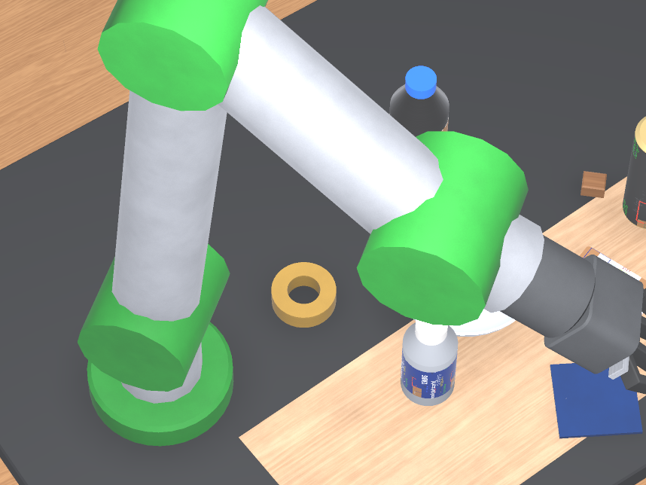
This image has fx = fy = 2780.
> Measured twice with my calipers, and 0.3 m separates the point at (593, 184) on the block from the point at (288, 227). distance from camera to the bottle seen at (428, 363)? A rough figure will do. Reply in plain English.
The distance between the lens and the bottle seen at (428, 363) is 2.5 m.
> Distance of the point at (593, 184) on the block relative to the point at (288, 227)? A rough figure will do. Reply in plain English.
A straight line from the point at (593, 184) on the block to the point at (288, 227) would be 0.3 m long.
